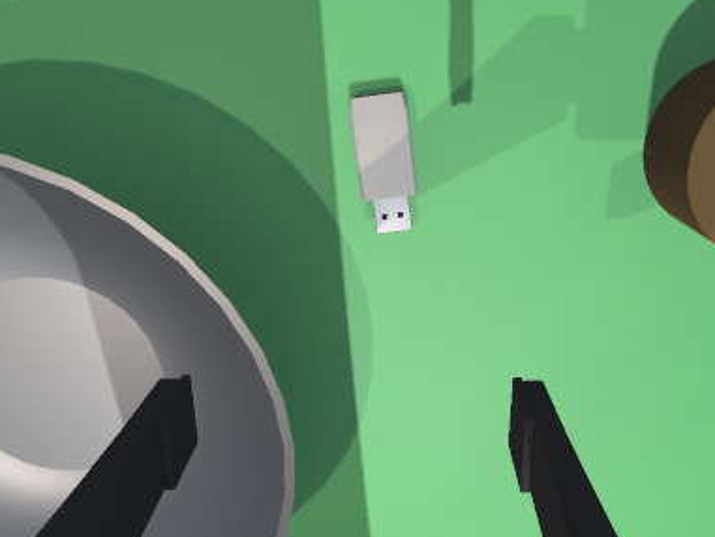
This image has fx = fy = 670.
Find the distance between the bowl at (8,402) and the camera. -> 254 millimetres
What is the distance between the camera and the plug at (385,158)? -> 215 millimetres
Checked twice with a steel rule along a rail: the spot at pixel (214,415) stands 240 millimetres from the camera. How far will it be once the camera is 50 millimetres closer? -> 190 millimetres
